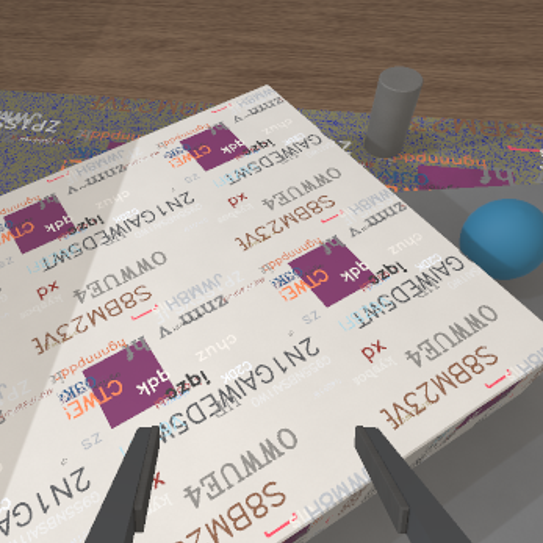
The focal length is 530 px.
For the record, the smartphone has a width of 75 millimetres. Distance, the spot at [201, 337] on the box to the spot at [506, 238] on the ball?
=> About 162 millimetres.
